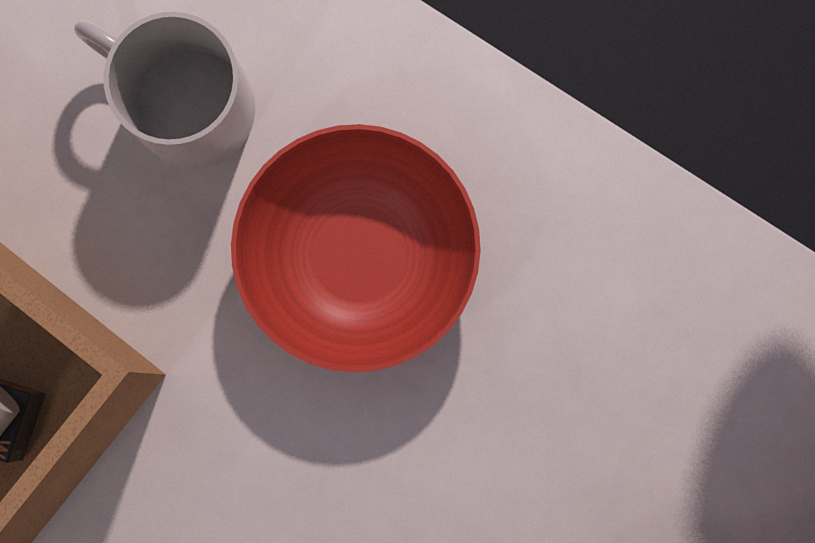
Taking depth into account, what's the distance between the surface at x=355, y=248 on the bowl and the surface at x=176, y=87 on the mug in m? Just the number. 0.155
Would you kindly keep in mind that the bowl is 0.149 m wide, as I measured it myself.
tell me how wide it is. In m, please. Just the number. 0.149
